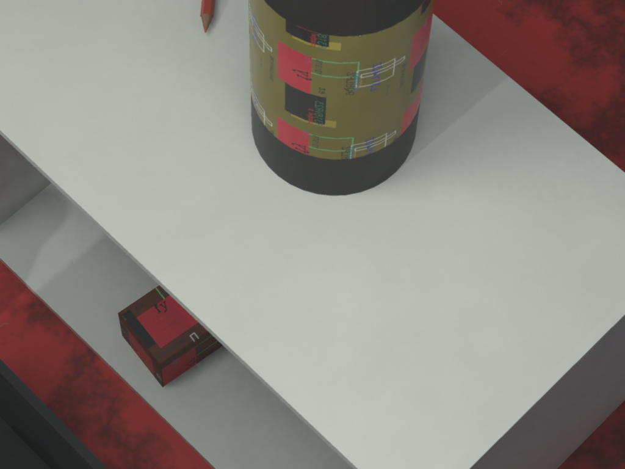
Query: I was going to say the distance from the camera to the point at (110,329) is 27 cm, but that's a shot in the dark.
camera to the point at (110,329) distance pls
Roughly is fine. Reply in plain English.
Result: The camera sees the point at (110,329) at a depth of 117 cm.
